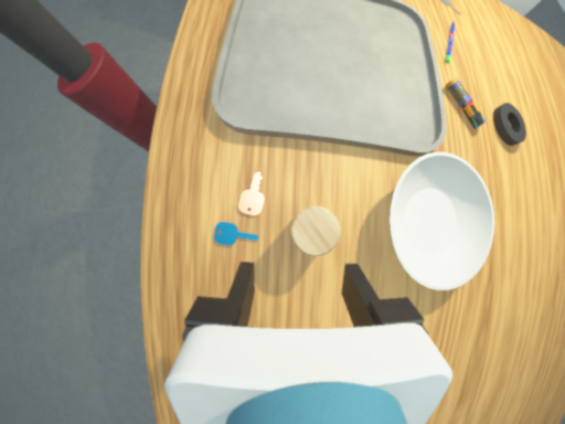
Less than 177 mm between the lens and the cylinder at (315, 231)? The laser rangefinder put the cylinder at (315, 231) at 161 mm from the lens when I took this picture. Yes
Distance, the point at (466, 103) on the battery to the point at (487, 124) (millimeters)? 44 mm
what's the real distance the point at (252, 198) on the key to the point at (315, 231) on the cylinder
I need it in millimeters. 59 mm
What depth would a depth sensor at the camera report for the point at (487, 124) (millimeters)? 210 mm
